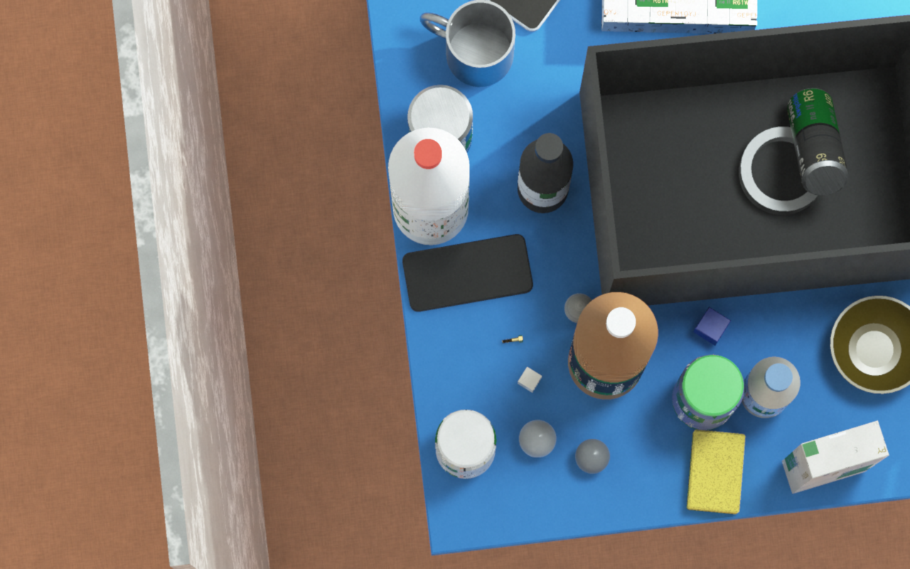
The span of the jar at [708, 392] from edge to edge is 0.2 feet.
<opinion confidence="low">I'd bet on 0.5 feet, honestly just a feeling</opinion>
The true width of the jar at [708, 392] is 0.2 feet.
